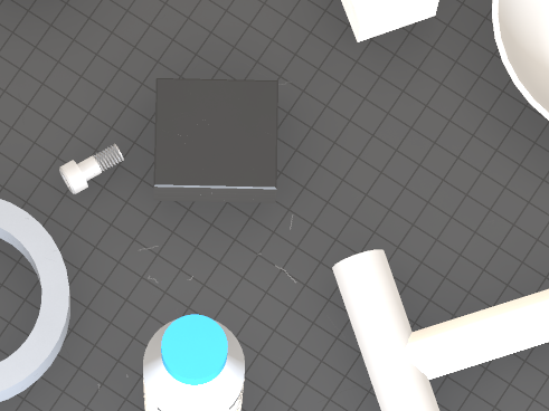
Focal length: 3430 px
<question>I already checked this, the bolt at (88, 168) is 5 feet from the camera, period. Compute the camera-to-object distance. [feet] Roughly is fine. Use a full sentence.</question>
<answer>In camera coordinates, the bolt at (88, 168) has a depth of 5 feet.</answer>
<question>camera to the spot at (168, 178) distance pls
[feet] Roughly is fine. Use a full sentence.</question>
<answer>Seen from the camera, the spot at (168, 178) lies at a depth of 5 feet.</answer>
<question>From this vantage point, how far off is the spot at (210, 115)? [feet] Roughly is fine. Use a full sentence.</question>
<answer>The spot at (210, 115) is at a depth of 5 feet.</answer>
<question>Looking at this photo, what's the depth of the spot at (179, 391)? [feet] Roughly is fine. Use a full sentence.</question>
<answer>Measured from the camera, the spot at (179, 391) is 5 feet away.</answer>
